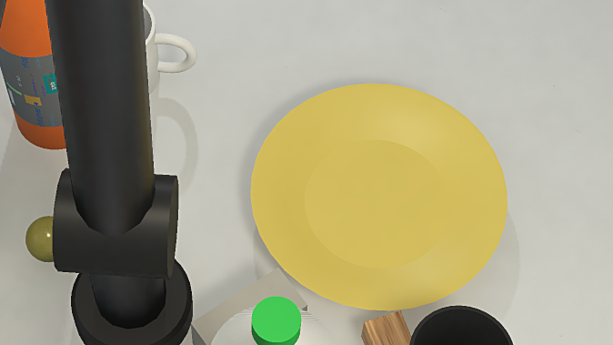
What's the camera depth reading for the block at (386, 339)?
110.5cm

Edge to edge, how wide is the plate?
22.3cm

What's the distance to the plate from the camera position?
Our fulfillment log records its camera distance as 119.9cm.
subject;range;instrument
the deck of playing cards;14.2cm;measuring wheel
119.9cm

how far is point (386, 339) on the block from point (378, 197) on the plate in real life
14.9cm

